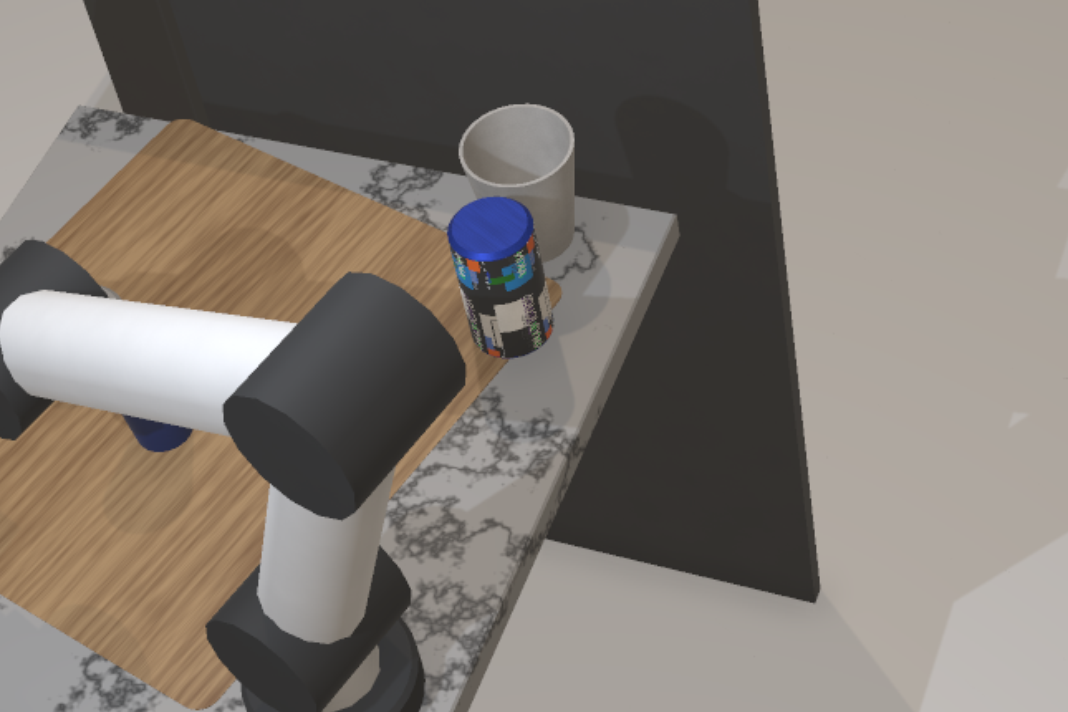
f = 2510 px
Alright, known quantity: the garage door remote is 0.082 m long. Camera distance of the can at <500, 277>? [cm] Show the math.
True size ~ 6.3 cm
Opposite edges: (461, 286), (542, 268)
Size in pixels = sqrt((542 - 461)**2 + (286 - 268)**2) = 83 px
Depth = focal length * true size / size in pixels = 2510 * 6.3 / 83 = 190.5 cm
